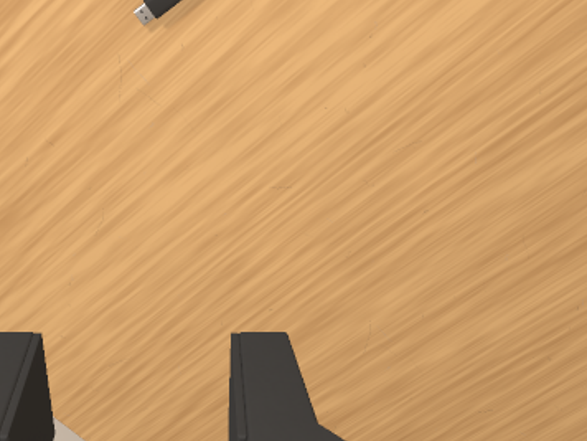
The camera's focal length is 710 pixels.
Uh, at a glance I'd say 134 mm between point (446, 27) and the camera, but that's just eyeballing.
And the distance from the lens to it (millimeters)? 357 mm
